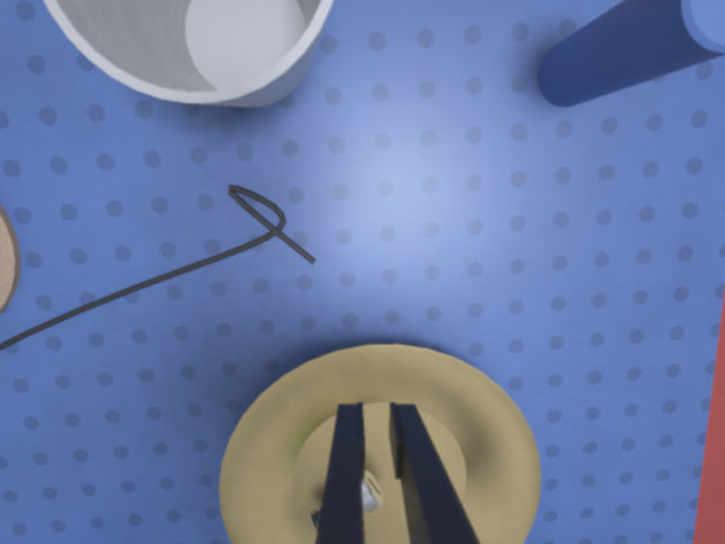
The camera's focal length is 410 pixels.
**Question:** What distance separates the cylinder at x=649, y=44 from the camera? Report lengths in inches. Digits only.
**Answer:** 5

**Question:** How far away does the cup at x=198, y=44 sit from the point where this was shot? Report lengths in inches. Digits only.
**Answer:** 7

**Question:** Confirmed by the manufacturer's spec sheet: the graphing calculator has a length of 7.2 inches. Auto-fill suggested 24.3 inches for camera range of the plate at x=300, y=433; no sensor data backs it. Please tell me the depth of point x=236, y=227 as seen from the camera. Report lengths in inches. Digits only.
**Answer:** 7.9

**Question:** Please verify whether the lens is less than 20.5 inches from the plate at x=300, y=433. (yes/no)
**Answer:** Yes.

